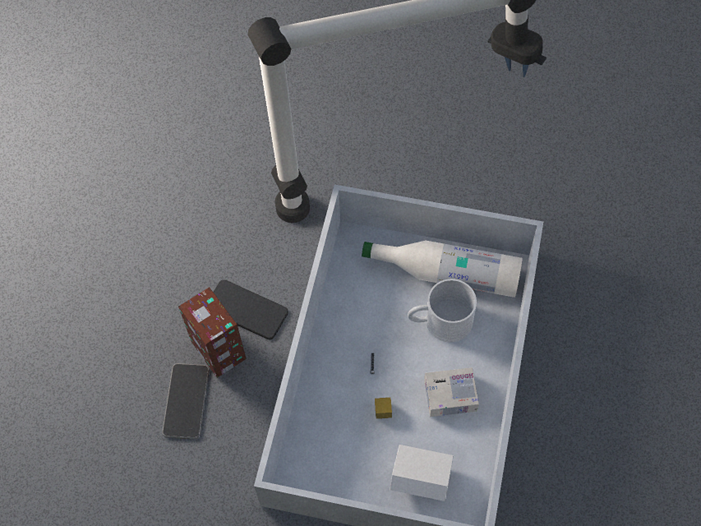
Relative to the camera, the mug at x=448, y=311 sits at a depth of 7 feet.
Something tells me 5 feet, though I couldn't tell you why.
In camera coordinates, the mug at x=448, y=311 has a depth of 7 feet.
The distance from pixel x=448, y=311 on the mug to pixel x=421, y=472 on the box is 1 foot.
